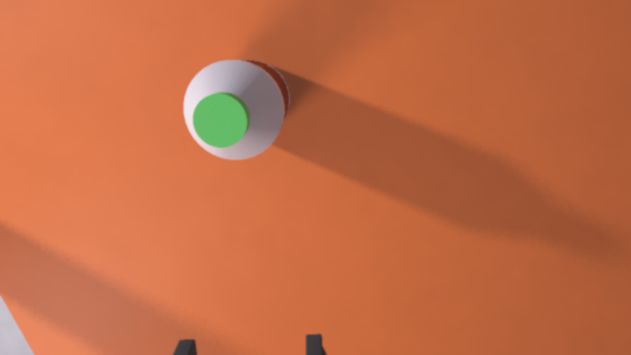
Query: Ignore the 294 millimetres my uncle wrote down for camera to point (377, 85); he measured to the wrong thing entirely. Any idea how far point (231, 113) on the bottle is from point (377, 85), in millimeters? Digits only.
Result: 181
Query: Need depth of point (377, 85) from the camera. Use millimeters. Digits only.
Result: 371
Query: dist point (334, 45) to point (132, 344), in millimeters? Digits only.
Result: 368
